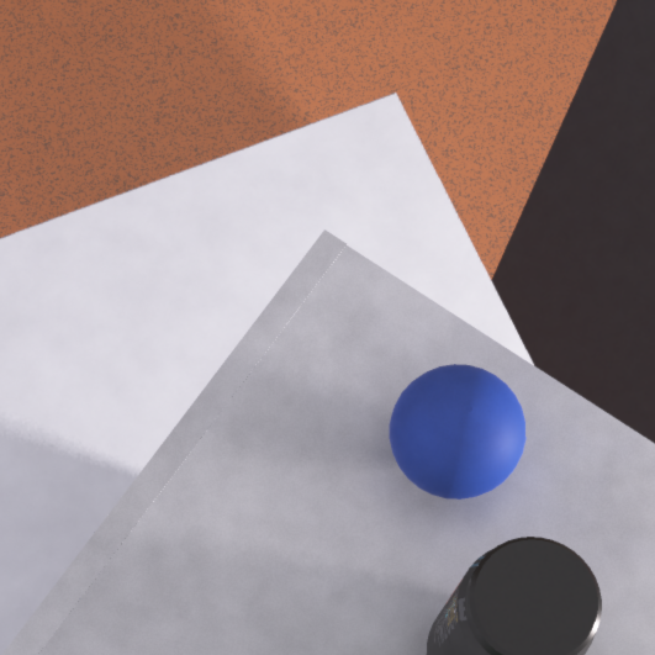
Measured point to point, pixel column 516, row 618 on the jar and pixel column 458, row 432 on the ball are 12 centimetres apart.
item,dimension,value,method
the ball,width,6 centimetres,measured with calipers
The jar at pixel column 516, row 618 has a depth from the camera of 76 centimetres.
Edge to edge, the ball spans 6 centimetres.
